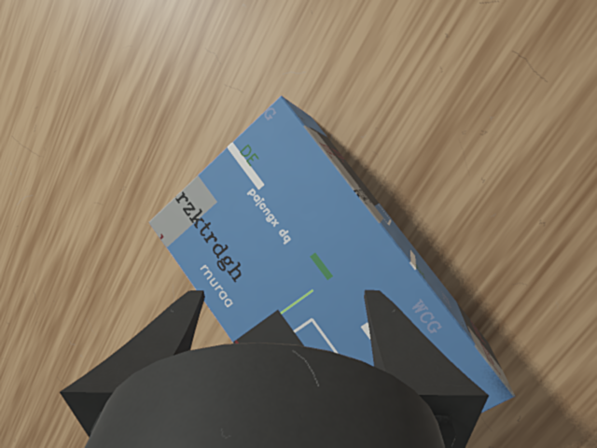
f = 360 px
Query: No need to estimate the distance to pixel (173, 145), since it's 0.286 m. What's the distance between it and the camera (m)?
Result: 0.286 m.
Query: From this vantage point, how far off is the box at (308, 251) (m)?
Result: 0.196 m.
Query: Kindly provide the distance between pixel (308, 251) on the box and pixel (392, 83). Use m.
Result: 0.125 m.
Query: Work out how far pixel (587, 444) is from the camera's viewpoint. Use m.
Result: 0.223 m.
